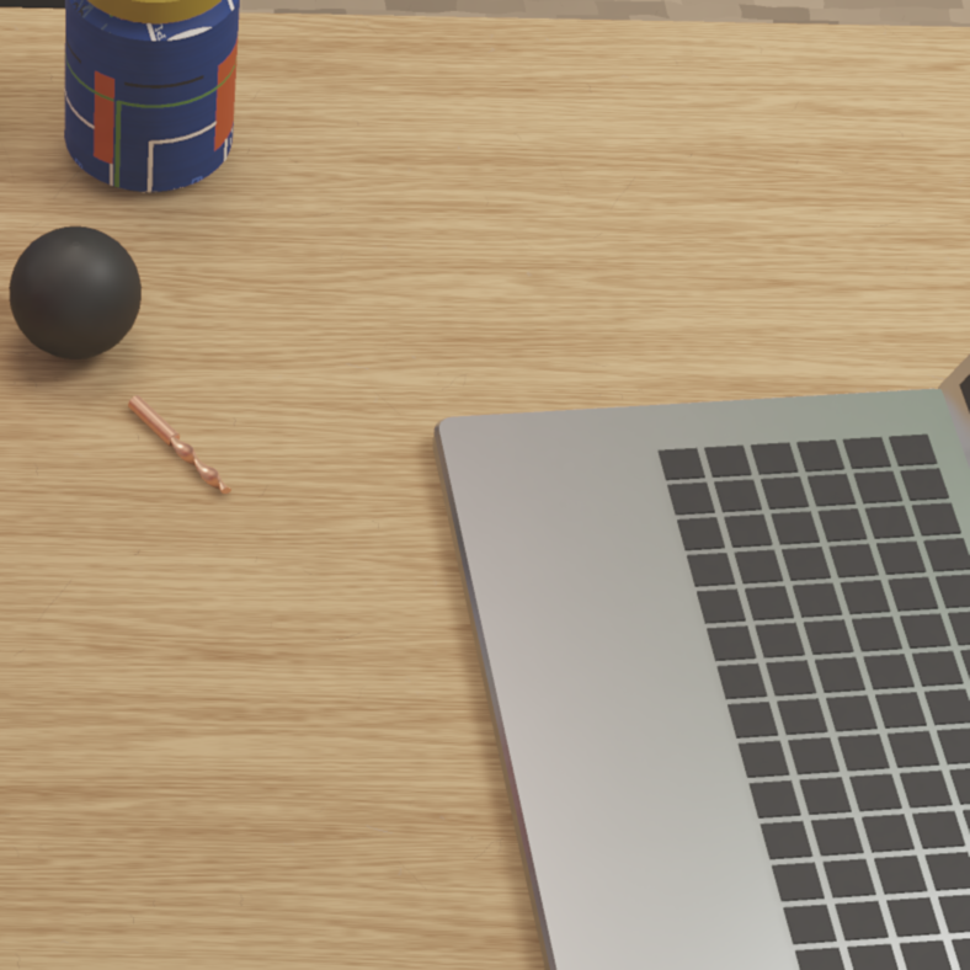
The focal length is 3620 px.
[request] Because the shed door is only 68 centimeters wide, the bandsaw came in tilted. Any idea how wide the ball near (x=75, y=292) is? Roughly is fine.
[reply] about 5 centimeters
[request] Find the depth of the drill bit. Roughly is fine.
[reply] about 147 centimeters
